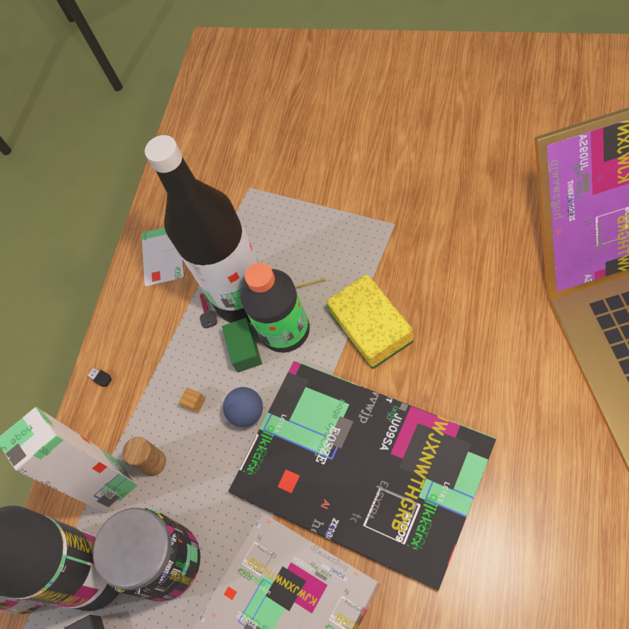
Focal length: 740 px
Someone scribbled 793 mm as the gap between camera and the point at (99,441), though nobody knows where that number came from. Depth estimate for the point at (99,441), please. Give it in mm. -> 890 mm.
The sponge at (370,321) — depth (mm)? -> 858 mm.
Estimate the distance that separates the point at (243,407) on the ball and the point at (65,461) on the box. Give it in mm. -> 200 mm.
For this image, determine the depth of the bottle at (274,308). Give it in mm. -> 807 mm.
